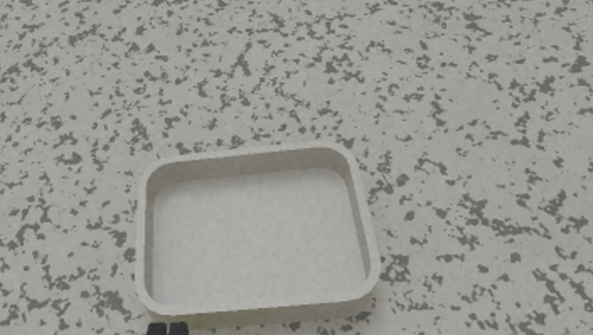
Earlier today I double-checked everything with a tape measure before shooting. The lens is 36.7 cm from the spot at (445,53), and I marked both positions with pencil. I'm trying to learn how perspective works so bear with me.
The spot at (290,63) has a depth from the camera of 36.3 cm.
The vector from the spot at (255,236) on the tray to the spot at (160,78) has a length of 13.3 cm.
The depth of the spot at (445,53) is 36.7 cm.
